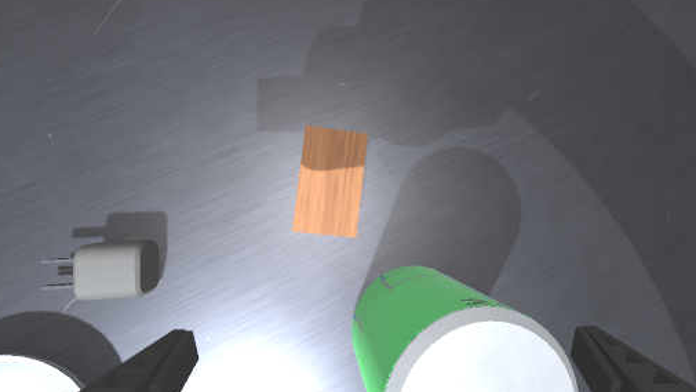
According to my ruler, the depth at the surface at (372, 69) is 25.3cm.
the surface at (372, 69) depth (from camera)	25.3cm
